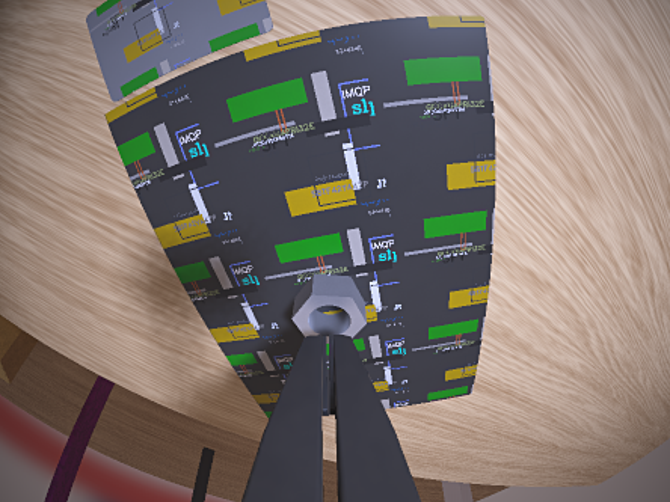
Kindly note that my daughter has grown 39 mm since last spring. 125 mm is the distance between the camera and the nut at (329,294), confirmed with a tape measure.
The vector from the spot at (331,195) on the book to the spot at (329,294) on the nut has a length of 38 mm.
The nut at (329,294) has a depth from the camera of 125 mm.
